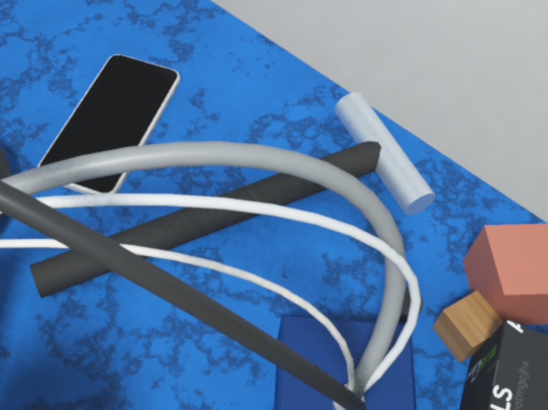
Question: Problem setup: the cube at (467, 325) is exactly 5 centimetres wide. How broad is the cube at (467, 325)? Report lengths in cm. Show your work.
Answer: Real span = 5.0 cm (from the question)
So the width is 5.0 cm.
